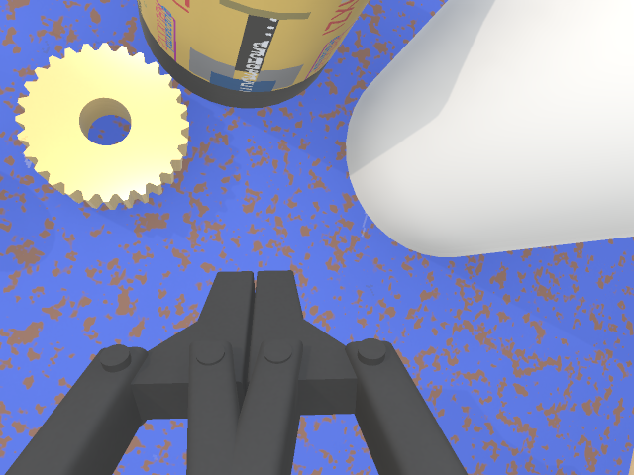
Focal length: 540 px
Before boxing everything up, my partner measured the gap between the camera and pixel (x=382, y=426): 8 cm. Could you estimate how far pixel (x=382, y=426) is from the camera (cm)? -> 8 cm
